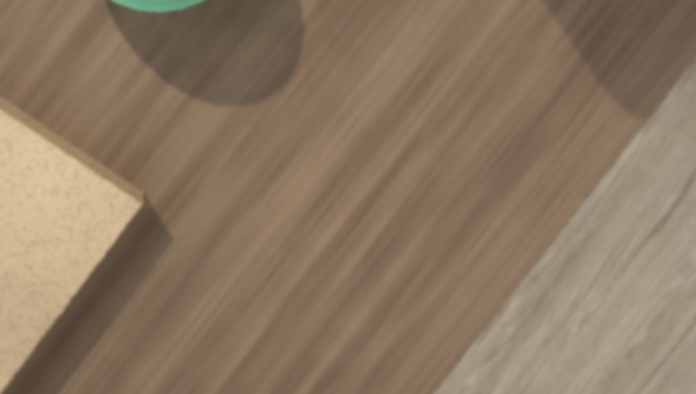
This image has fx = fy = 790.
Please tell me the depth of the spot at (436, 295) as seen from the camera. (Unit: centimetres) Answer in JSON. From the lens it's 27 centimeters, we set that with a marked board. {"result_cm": 27}
